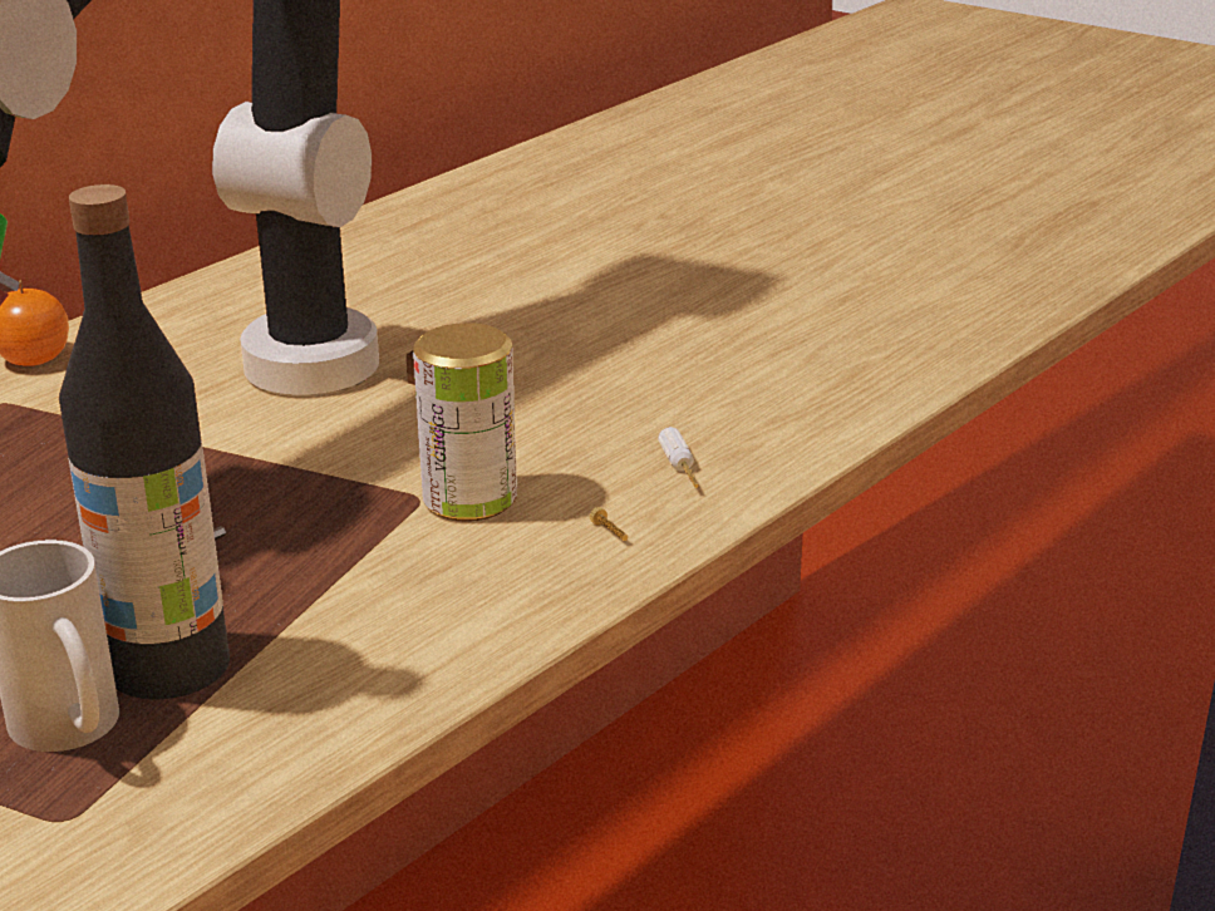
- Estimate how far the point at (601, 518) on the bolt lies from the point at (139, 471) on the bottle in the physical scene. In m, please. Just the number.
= 0.356
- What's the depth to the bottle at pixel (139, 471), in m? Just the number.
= 1.047
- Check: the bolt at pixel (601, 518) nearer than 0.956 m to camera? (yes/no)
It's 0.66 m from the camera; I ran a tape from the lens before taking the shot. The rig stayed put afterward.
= Yes
